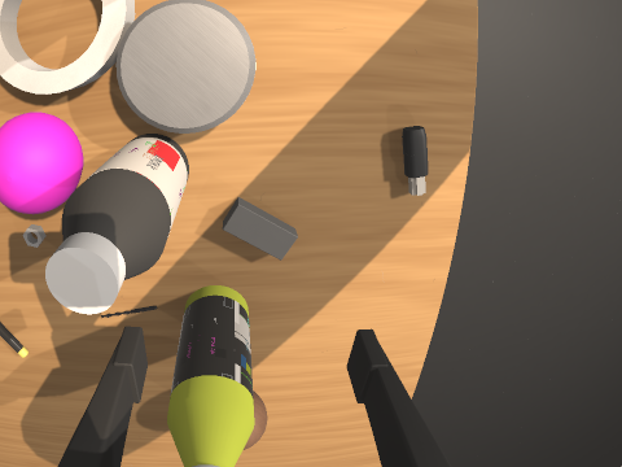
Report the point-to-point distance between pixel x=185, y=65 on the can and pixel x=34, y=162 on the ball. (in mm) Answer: 106 millimetres.
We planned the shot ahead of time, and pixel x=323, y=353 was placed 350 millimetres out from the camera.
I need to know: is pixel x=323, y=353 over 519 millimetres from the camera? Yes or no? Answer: No.
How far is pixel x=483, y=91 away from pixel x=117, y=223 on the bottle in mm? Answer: 1190 millimetres.
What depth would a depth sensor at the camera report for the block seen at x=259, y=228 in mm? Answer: 270 millimetres.
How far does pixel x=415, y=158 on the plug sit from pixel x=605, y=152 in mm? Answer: 1494 millimetres.
